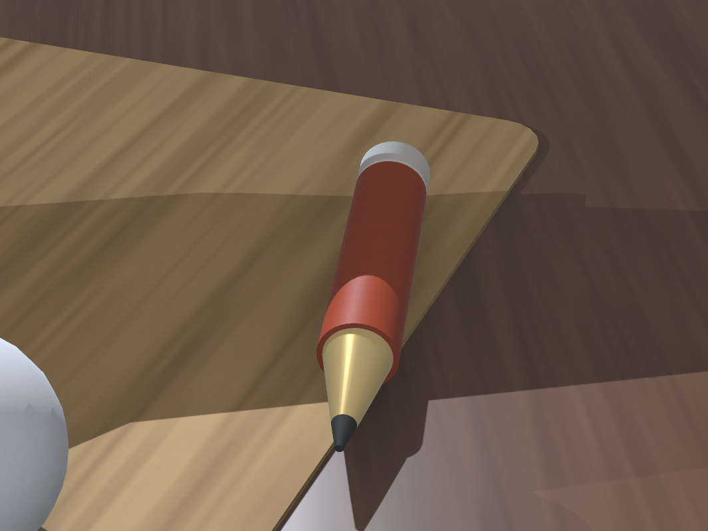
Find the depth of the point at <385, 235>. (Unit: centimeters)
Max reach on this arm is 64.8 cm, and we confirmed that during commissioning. 32.6 cm
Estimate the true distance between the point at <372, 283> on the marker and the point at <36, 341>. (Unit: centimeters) 7.3 cm
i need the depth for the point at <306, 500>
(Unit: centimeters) 28.6 cm
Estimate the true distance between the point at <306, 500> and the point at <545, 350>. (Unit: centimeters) 6.2 cm
